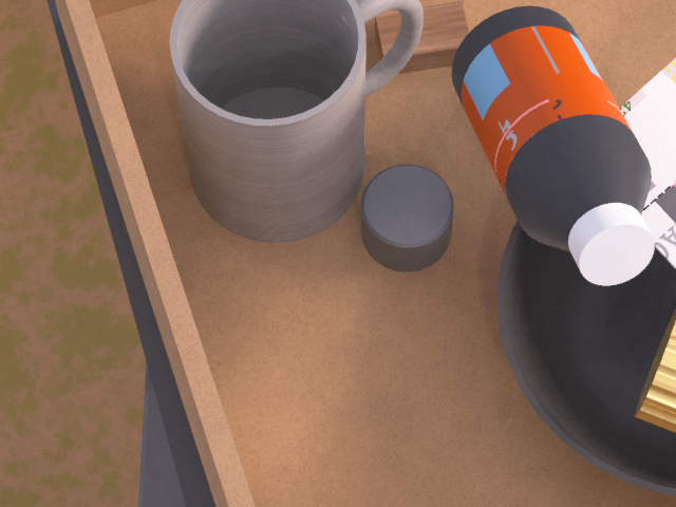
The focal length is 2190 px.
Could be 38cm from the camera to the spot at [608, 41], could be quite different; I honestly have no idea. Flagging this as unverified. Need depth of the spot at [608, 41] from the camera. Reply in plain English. The camera depth at the spot at [608, 41] is 101.8cm.
